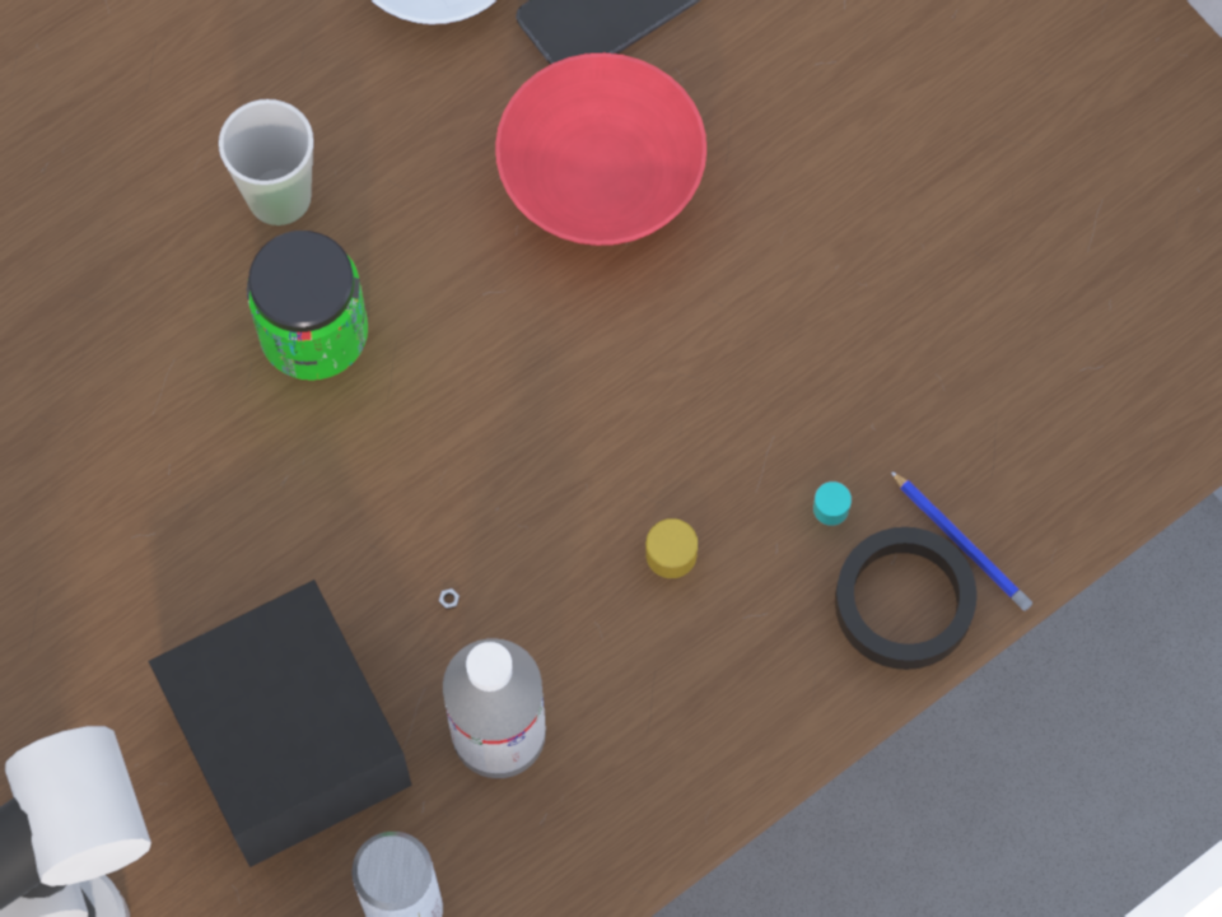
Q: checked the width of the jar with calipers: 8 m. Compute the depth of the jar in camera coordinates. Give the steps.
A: 8 m can't be right, so I'll go by the picture.
Physical span ≈ 7.9 cm
Opposite edges: (253, 318), (361, 291)
Span in pixels = √((361 - 253)² + (318 - 291)²) = 111 px
Focal length ≈ 3030 px
Depth = focal length · physical span / span in pixels = 3030 · 7.9 / 111 = 215.6 cm
